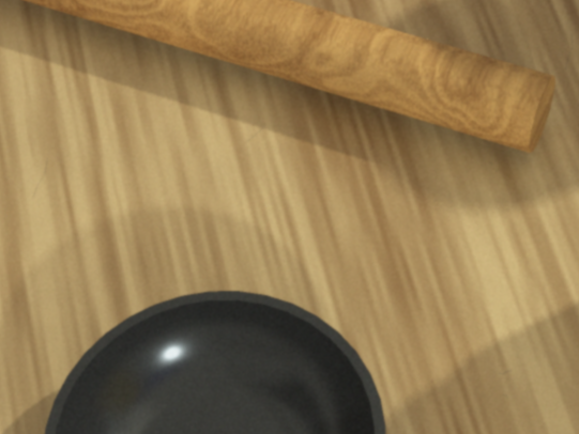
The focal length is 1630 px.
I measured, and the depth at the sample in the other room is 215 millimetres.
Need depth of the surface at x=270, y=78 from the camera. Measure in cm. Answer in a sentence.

Measured from the camera, the surface at x=270, y=78 is 52.9cm away.

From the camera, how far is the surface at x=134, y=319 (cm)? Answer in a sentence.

Along the camera's viewing axis, the surface at x=134, y=319 is 45.8cm out.

